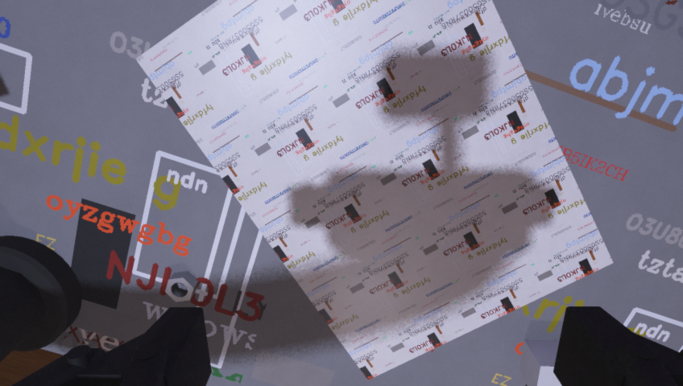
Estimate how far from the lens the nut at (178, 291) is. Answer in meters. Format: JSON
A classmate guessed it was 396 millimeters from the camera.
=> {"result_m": 0.318}
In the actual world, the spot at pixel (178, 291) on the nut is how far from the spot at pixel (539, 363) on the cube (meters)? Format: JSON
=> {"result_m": 0.274}
